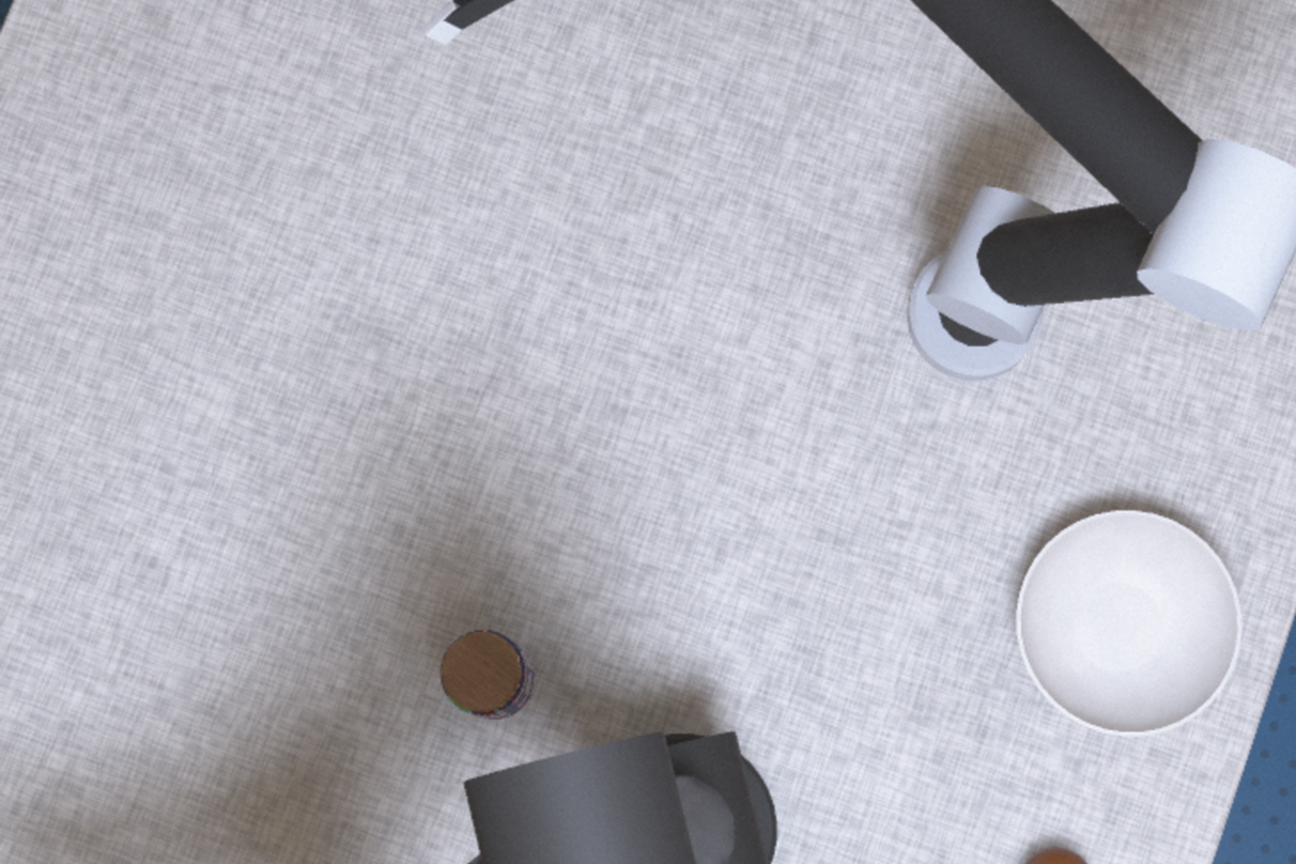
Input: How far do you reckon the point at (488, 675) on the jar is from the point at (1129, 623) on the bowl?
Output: 0.5 m
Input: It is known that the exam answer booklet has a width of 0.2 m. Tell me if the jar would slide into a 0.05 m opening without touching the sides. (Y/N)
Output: N
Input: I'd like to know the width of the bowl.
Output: 0.16 m
